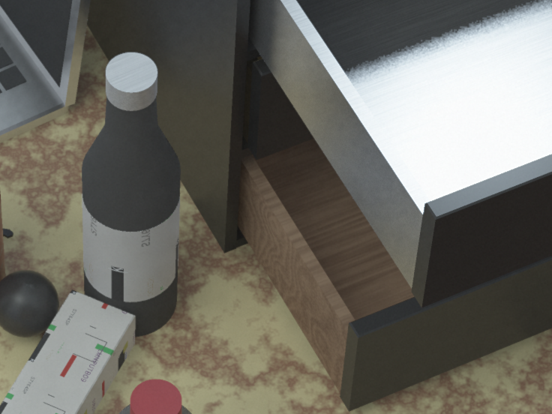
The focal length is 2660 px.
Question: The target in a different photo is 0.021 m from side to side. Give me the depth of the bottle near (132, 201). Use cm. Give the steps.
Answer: Actual size ≈ 5.9 cm
Edge pixels: (82, 194), (179, 194)
Apparent size = 179 - 82 = 97 px
Distance from the camera = focal length · actual size / apparent size = 2660 · 5.9 / 97 = 161.8 cm
